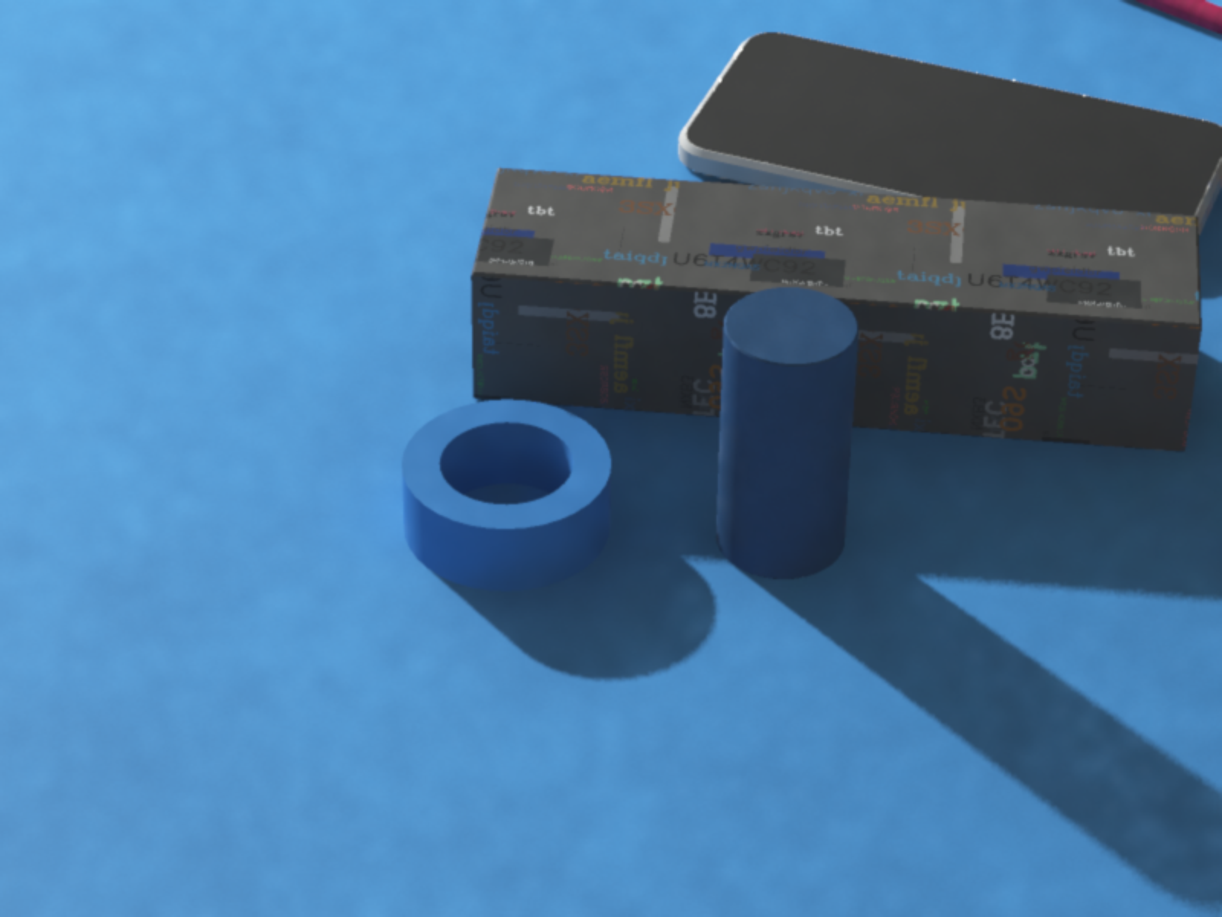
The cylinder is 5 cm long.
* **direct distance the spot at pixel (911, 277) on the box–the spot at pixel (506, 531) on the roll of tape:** 9 cm.
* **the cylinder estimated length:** 5 cm.
